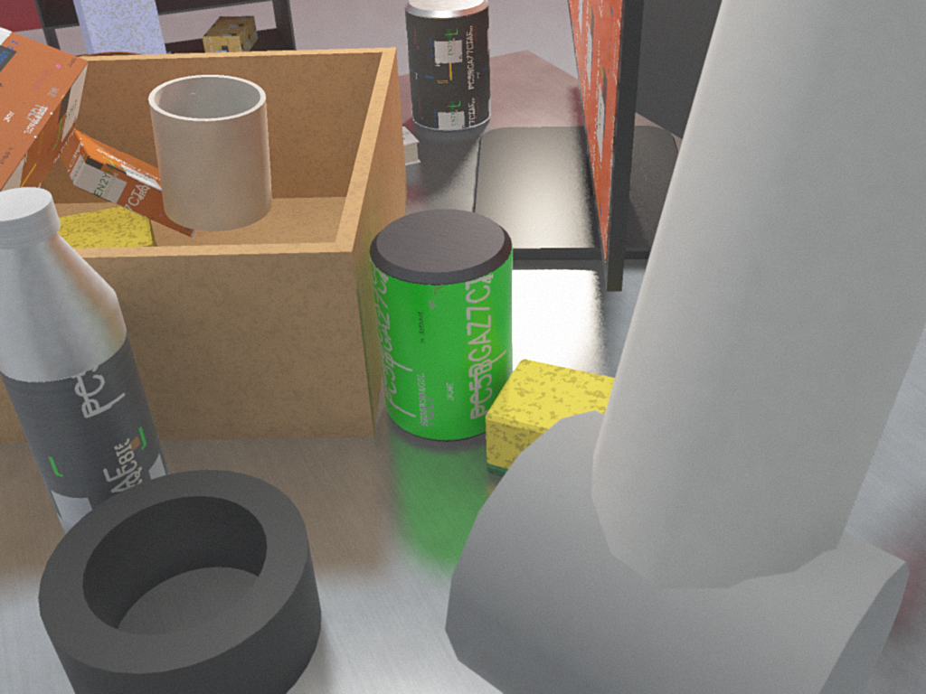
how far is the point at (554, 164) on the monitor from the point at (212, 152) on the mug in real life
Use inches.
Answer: Just about 12.1 inches.
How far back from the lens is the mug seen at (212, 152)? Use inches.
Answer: Estimated at 23.2 inches.
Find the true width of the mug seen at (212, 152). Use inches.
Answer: 2.7 inches or so.
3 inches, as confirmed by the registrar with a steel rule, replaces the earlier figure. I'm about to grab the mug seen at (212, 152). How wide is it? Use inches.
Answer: It's 3 inches, as stated.
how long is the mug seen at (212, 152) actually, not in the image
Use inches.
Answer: It's 4.6 inches long.
